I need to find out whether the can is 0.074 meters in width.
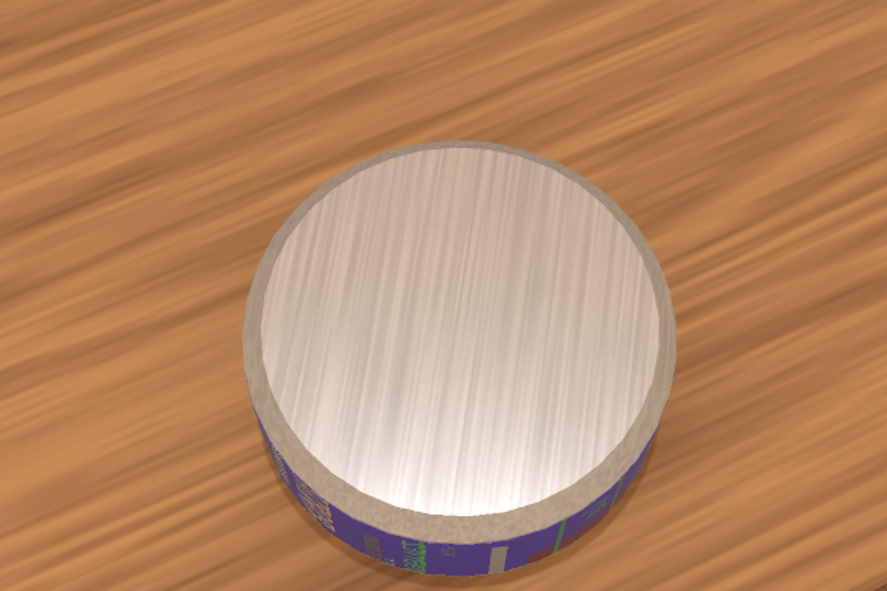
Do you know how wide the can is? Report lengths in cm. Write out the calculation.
Distance ~ 28.6 cm
Edges: (255, 276), (652, 435)
Apparent span = sqrt((652 - 255)**2 + (435 - 276)**2) = 428 px
Focal length ~ 1480 px
Real span = distance * apparent span / focal length = 28.6 * 428 / 1480 = 8.3 cm
